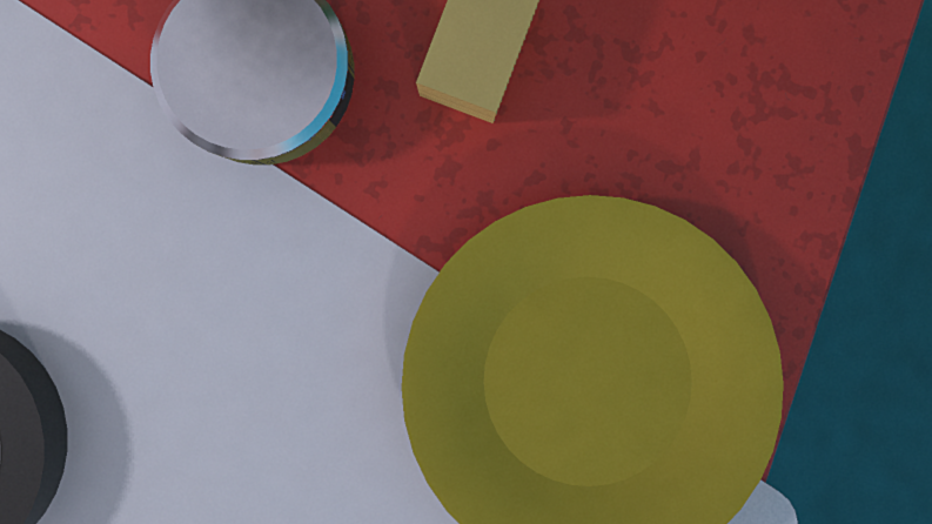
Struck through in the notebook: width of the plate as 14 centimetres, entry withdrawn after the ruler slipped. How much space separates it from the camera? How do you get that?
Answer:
Actual size ≈ 16.6 cm
Edges: (457, 252), (727, 522)
Size in pixels = √((727 − 457)² + (522 − 252)²) = 382 px
Focal length ≈ 930 px
Depth = focal length × actual size / size in pixels = 930 × 16.6 / 382 = 40.4 cm
